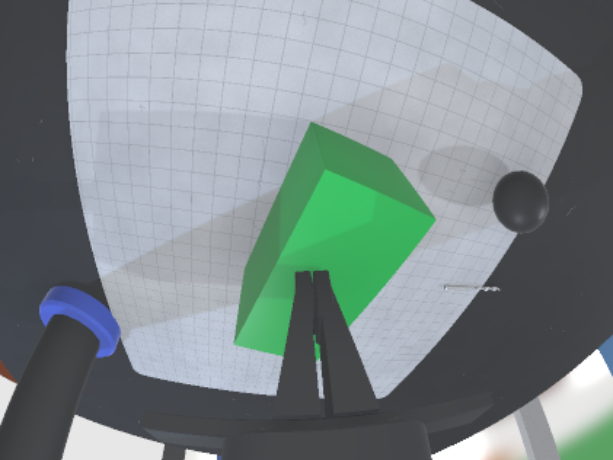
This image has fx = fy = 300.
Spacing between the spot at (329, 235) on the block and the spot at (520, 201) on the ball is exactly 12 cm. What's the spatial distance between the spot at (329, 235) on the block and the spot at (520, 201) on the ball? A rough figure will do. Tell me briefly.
From what you told me, 12 cm.

